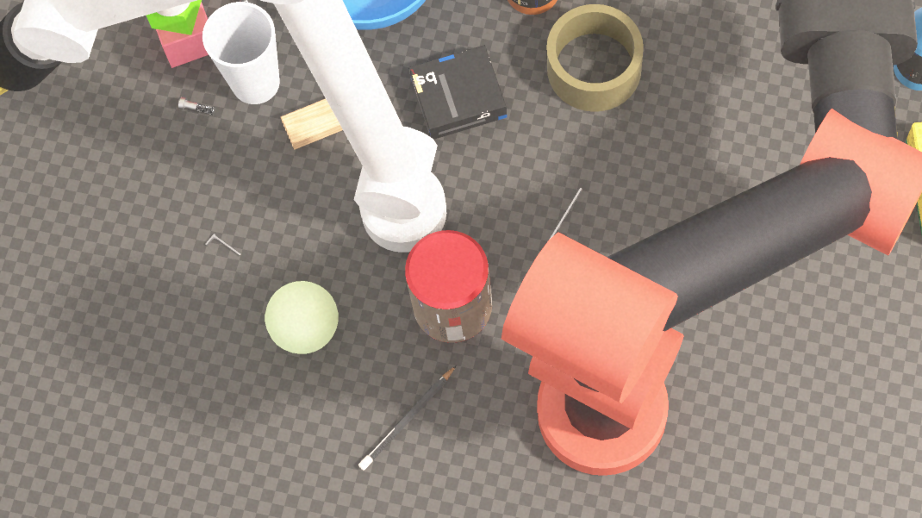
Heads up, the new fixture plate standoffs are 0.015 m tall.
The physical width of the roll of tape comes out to 0.09 m.
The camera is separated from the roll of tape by 1.92 m.
